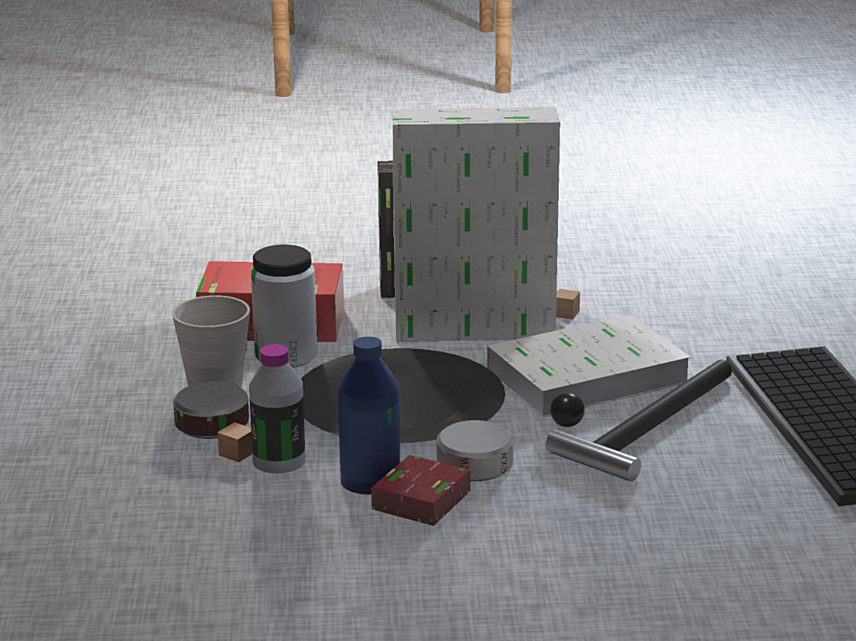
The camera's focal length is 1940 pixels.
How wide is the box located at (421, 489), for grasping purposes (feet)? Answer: 0.3
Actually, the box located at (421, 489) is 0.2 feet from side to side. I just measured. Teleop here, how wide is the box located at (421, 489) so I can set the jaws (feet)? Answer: 0.2
